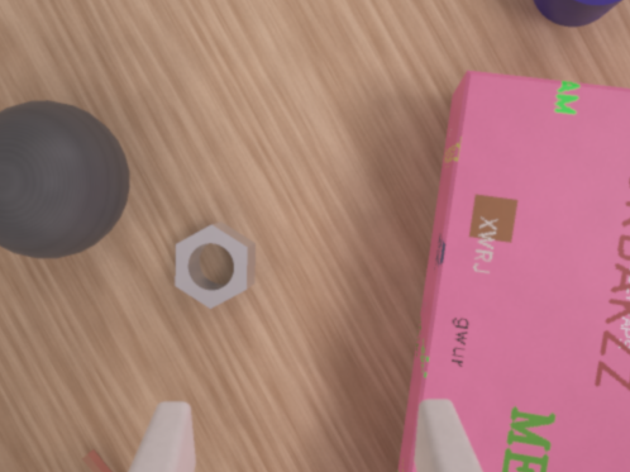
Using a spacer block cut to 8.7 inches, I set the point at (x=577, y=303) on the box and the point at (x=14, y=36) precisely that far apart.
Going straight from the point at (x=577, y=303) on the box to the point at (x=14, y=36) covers 8.7 inches.
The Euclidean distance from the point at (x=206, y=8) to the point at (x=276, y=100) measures 1.7 inches.
